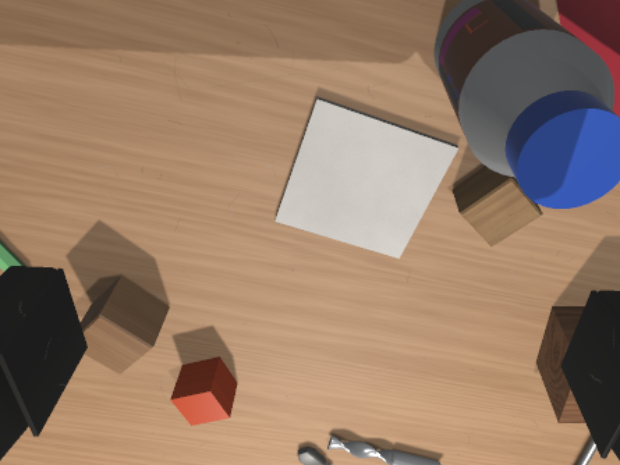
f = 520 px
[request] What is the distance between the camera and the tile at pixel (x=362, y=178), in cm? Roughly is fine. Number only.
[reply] 26
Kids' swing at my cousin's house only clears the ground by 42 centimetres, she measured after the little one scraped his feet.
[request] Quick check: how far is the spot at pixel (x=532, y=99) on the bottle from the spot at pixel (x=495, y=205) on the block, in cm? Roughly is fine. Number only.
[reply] 10
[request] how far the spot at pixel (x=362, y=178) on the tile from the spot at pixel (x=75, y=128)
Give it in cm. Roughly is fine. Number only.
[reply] 14
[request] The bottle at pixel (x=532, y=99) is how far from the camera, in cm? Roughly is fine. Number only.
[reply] 14
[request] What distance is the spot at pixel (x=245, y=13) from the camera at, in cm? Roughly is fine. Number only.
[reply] 22
